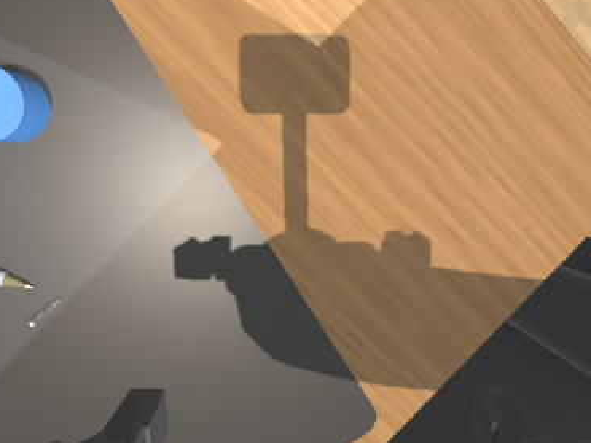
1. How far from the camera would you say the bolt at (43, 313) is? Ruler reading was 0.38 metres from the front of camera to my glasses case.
0.428 metres.
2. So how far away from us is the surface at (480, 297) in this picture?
0.462 metres.
